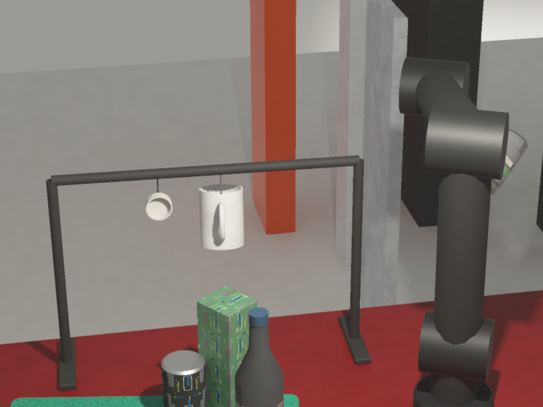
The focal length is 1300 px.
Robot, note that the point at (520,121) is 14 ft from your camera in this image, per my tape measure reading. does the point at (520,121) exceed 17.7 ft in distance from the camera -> No.
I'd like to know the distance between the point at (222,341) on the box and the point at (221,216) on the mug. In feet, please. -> 0.5
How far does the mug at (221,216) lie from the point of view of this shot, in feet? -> 5.4
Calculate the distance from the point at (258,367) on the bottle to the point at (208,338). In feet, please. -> 0.6
